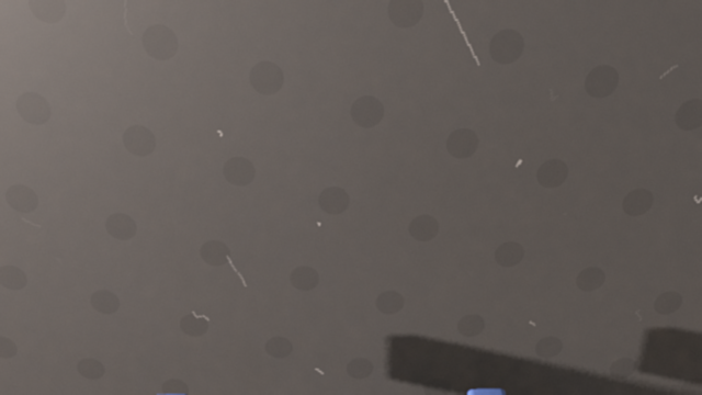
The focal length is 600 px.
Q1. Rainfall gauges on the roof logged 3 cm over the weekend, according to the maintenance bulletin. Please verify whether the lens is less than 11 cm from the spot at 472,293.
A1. No.

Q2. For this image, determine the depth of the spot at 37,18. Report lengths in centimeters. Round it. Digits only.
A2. 14

